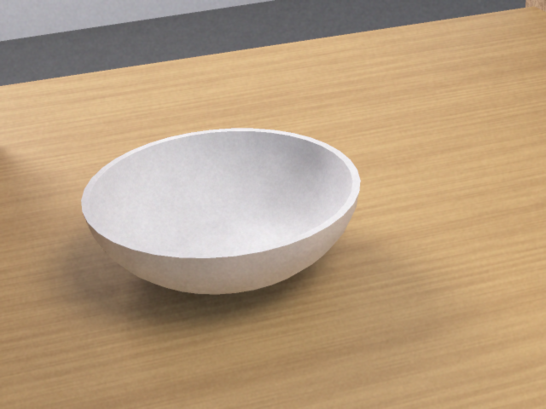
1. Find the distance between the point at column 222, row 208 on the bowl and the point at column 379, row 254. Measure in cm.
7.5
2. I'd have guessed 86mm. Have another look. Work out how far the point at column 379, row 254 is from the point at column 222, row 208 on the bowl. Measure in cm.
7.5
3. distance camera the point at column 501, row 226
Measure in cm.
40.2
